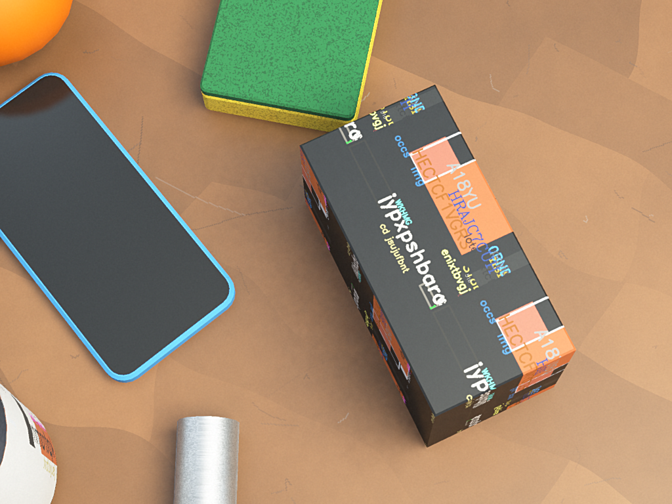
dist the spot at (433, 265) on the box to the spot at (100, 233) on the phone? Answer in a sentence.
It's about 16.6 cm.
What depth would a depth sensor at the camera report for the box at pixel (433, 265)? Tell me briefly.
Approximately 62.8 cm.
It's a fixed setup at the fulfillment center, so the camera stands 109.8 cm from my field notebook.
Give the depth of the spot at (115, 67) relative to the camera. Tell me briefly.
73.7 cm or so.
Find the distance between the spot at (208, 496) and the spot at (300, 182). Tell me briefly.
About 15.5 cm.
